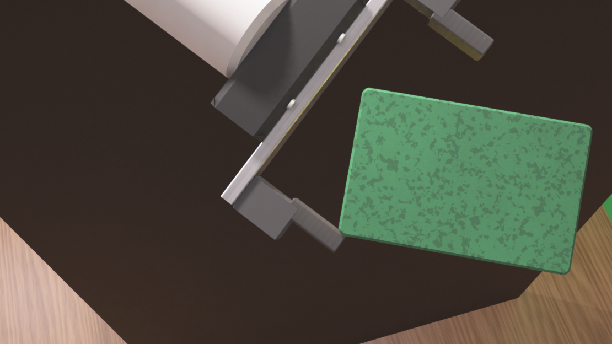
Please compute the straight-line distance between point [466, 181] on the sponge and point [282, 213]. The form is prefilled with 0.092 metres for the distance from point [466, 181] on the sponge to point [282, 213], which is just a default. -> roughly 0.076 metres
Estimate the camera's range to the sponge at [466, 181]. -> roughly 0.281 metres
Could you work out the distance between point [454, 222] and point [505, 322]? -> roughly 1.184 metres
